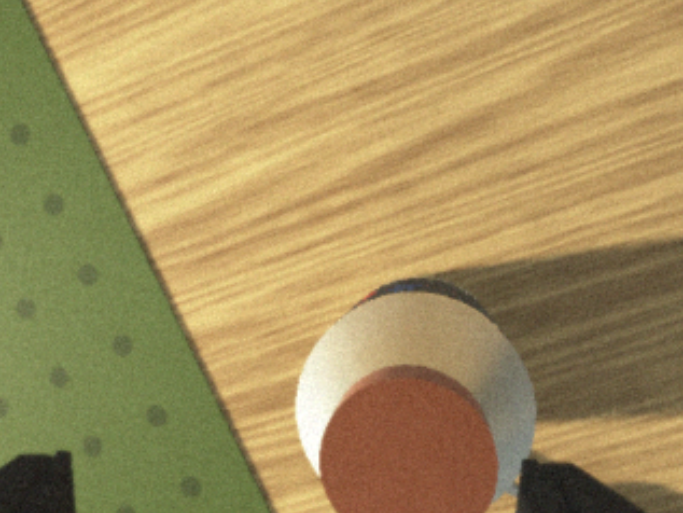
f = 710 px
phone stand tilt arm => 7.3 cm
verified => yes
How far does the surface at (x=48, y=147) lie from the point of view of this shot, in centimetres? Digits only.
25.2

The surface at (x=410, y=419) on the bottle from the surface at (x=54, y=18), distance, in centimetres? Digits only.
20.9

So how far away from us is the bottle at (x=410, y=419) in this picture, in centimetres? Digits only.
11.9

